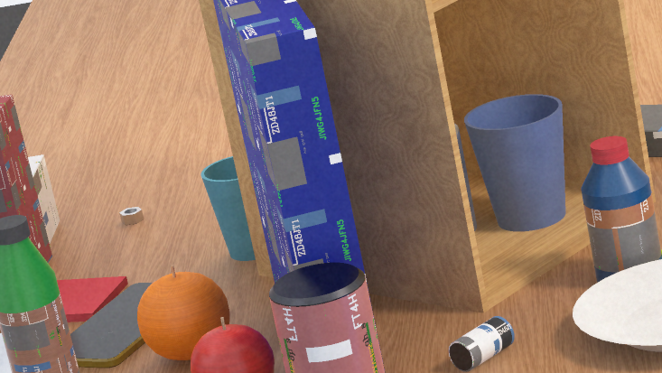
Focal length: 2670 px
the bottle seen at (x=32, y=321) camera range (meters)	2.1
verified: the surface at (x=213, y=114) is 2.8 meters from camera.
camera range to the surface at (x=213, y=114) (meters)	2.8
